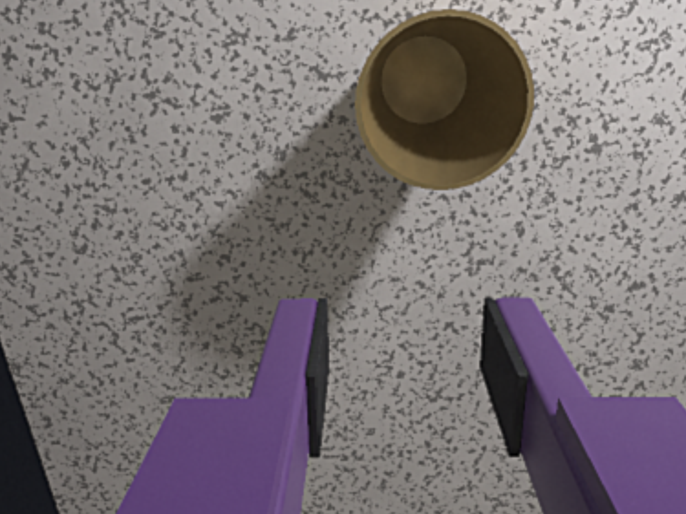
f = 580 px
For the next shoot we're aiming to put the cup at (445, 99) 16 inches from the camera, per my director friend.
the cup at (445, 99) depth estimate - 15 inches.
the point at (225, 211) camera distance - 17 inches.
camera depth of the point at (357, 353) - 18 inches.
